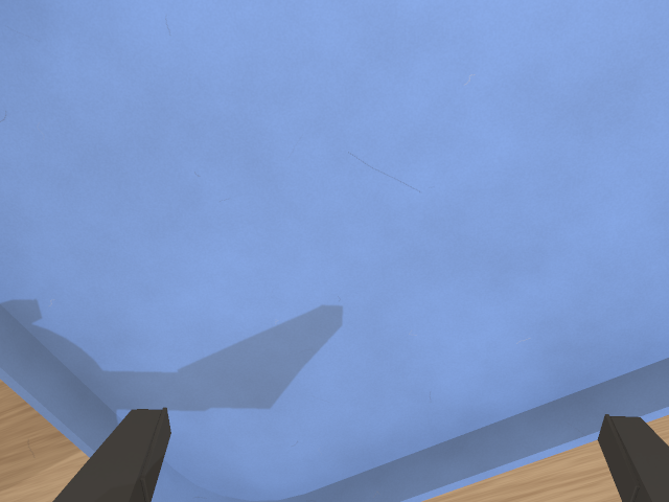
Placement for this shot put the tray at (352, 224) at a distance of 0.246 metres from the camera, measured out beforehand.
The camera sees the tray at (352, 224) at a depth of 0.246 metres.
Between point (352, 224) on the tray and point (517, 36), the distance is 0.083 metres.
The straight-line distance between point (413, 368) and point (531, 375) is 0.049 metres.
